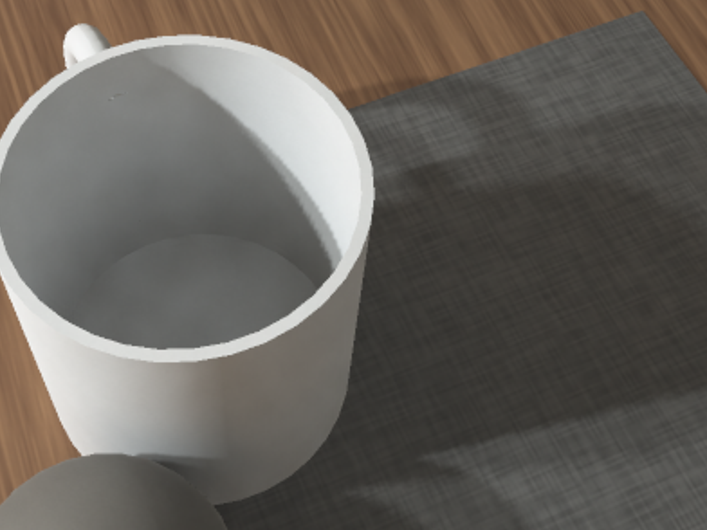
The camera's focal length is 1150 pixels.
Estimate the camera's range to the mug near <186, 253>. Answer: 36.2 cm.
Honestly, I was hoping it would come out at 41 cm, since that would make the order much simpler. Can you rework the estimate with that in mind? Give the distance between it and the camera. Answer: 36.2 cm.
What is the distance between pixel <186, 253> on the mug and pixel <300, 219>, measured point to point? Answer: 4.6 cm.
